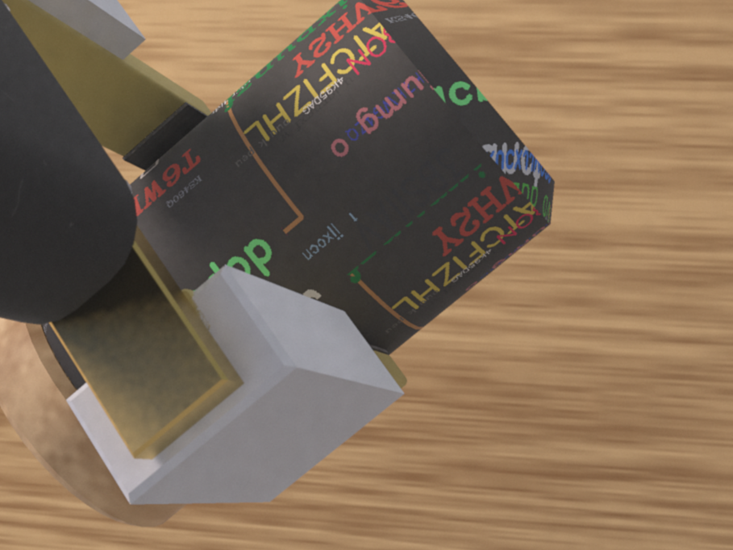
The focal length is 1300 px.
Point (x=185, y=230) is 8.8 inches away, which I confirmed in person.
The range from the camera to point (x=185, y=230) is 8.8 inches.
